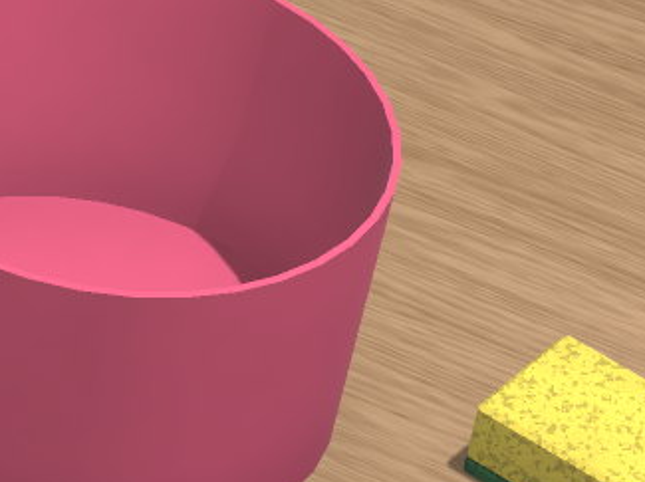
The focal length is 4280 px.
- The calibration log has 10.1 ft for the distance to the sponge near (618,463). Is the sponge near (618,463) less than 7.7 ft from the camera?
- No.
